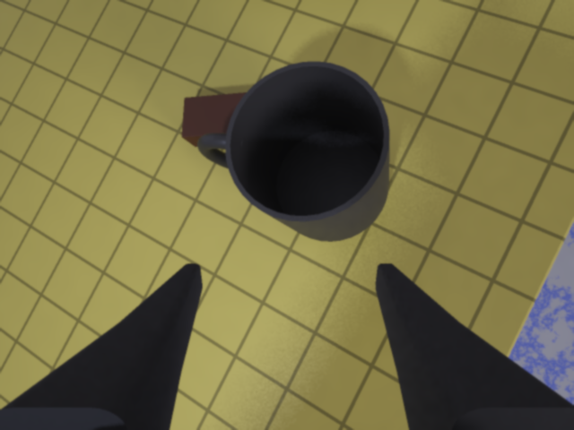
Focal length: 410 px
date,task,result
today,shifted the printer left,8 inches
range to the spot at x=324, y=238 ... 12 inches
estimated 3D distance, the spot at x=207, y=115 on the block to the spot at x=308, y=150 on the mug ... 3 inches
